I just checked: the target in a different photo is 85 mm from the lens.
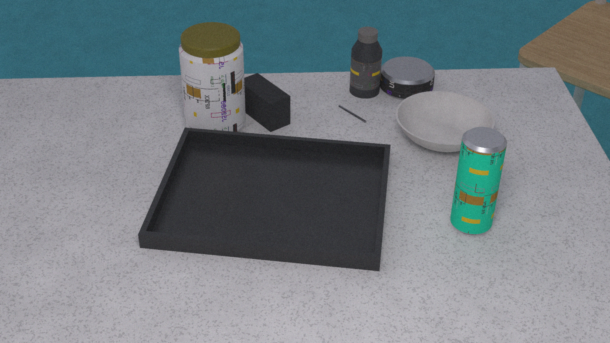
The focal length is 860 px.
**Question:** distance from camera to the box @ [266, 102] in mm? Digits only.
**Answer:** 1241

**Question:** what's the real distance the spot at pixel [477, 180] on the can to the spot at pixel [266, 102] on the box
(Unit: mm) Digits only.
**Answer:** 354

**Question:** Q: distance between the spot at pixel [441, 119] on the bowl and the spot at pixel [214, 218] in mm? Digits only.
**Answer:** 397

